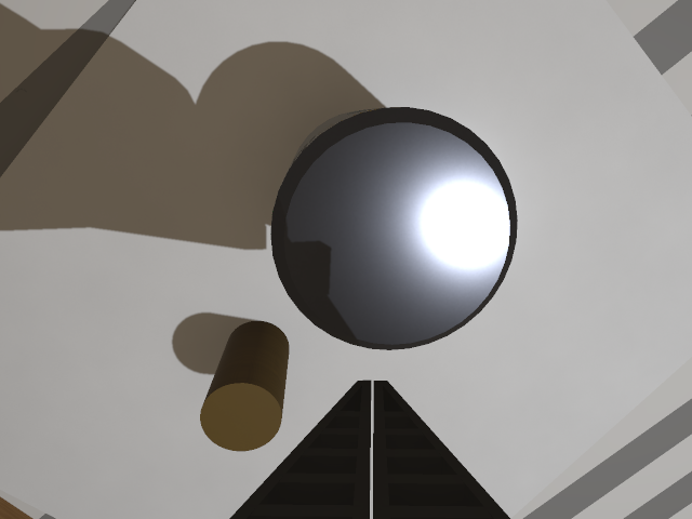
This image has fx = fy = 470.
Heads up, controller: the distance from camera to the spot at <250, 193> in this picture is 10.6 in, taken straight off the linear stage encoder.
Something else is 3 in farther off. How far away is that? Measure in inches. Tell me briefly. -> It works out to 13.6 in.
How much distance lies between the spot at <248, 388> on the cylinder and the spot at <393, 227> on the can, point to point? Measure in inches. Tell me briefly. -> It comes to 4.8 in.
